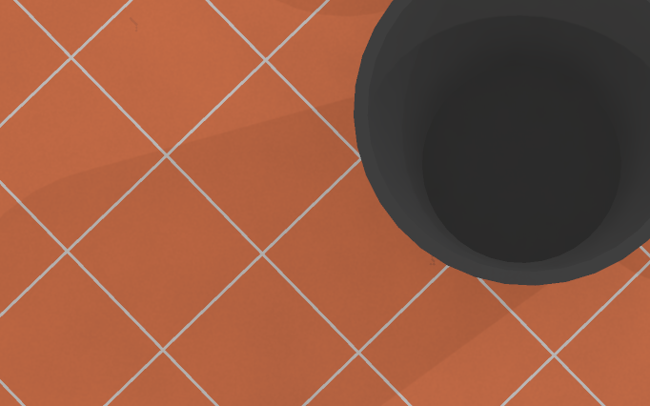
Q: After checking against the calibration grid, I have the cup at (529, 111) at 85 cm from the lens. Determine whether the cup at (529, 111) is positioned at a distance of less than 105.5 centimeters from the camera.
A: Yes.
